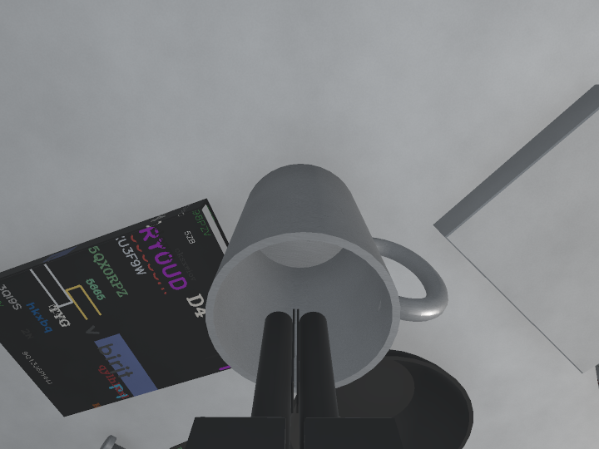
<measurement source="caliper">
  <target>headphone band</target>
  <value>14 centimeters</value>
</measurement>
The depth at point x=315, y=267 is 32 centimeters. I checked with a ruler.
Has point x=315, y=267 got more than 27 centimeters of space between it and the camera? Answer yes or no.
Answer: yes
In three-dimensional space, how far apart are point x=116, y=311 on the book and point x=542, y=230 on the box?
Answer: approximately 37 centimeters
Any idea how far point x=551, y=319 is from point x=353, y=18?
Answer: approximately 31 centimeters
